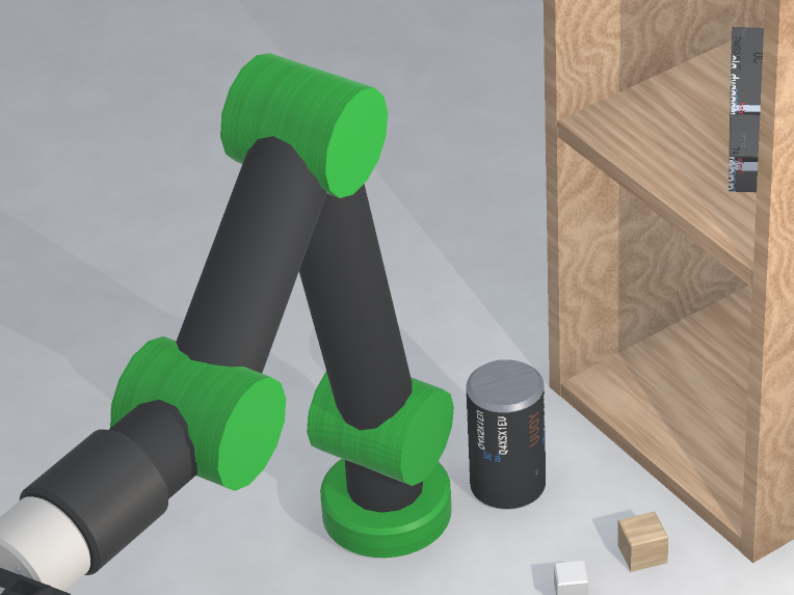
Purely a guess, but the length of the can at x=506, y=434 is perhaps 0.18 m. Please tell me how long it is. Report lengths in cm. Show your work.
Depth ≈ 238.9 cm
Opposite edges: (504, 359), (507, 509)
Size in pixels = √((507 − 504)² + (509 − 359)²) = 150 px
Focal length ≈ 2790 px
Real size = depth × size in pixels / focal length = 238.9 × 150 / 2790 = 12.8 cm
